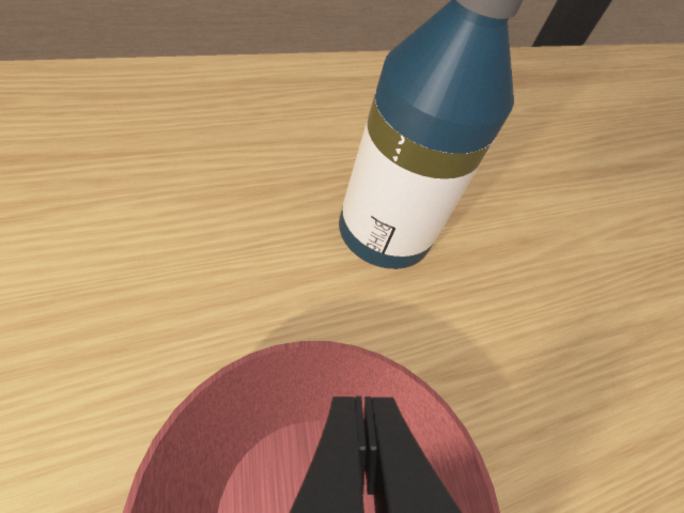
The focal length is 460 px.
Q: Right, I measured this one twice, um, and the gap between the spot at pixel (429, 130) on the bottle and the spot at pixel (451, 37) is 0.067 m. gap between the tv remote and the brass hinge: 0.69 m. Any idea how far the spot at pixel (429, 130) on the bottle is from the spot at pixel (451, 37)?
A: 0.067 m
